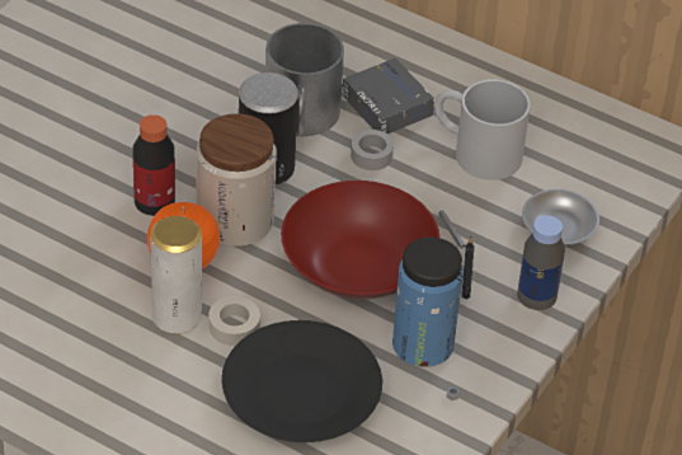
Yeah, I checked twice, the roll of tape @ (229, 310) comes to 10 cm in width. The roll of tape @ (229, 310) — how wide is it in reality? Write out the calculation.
Real span ≈ 10.0 cm (given)
Answer: 10.0 cm
